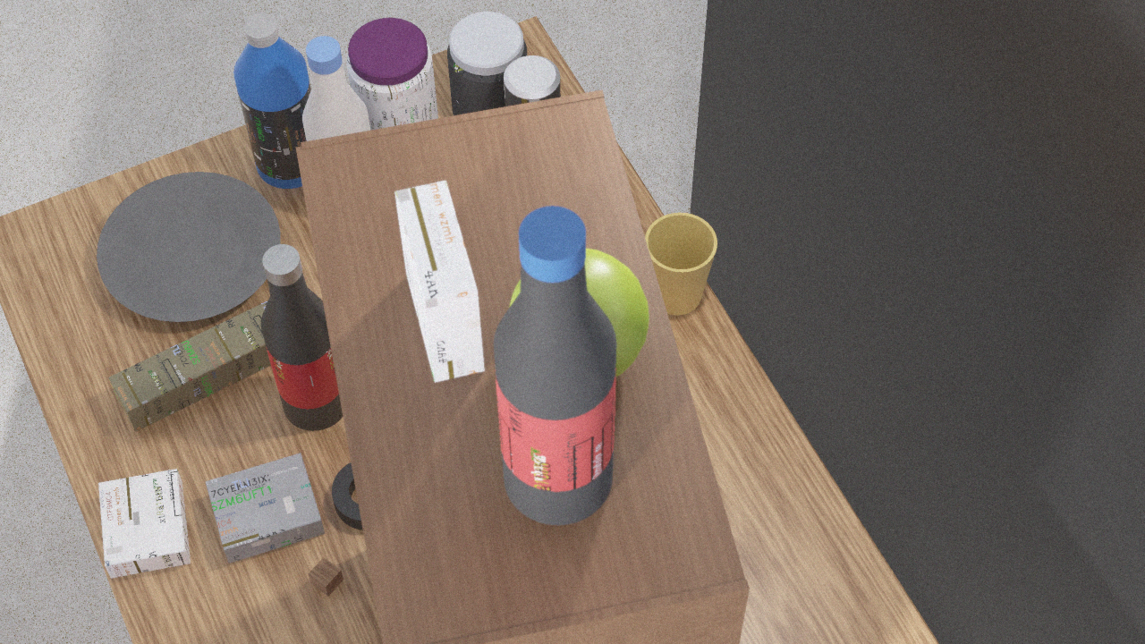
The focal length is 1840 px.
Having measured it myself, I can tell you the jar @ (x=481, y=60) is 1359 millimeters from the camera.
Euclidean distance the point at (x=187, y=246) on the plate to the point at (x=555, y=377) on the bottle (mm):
755
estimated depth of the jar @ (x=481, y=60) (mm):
1359
